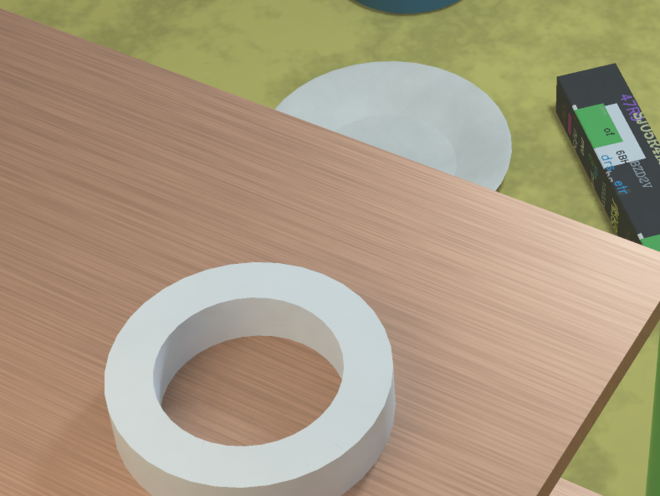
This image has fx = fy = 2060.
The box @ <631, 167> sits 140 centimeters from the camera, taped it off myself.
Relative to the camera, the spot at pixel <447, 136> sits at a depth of 147.6 centimeters.
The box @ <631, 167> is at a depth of 140 centimeters.
